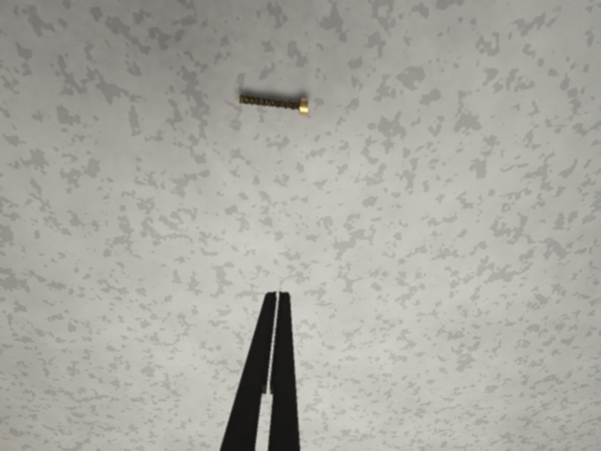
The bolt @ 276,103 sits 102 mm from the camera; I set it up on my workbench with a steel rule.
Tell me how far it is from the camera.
102 mm
